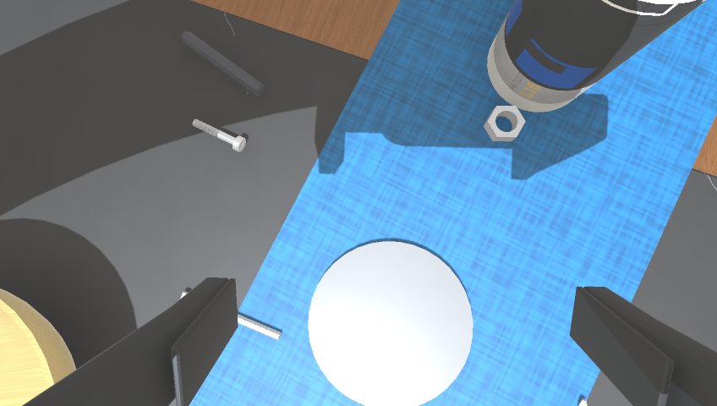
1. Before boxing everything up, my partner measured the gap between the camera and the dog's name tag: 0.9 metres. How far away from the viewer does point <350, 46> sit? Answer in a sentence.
The camera is 1.018 metres from point <350, 46>.
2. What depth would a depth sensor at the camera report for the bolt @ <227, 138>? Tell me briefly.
Somewhere near 0.248 metres.
